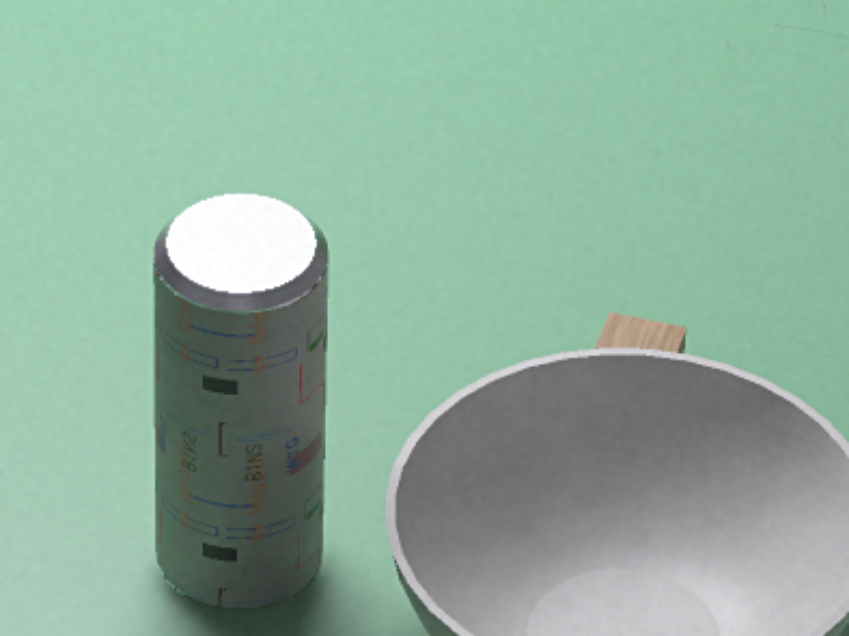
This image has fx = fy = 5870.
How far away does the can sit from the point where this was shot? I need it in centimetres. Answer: 178 cm
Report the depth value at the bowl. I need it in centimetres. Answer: 186 cm
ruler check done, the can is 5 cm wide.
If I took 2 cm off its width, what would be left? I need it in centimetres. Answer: 3 cm
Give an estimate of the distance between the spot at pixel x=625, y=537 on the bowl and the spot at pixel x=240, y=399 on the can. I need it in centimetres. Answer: 15 cm
